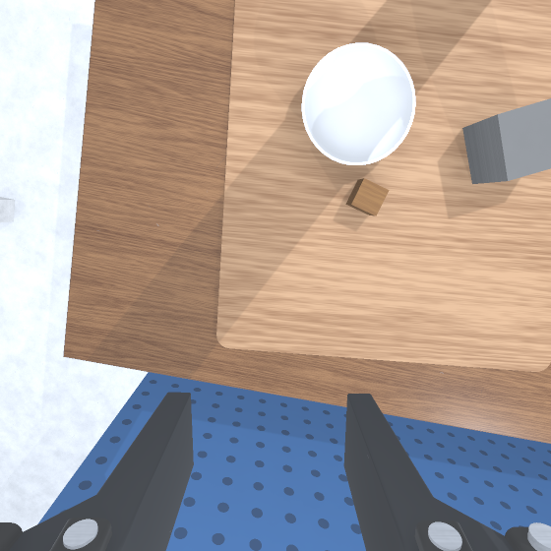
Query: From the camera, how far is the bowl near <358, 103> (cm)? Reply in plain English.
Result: Relative to the camera, the bowl near <358, 103> sits at a depth of 38.5 cm.
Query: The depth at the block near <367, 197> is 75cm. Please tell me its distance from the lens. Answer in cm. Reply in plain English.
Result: Measured from the camera, the block near <367, 197> is 75 cm away.
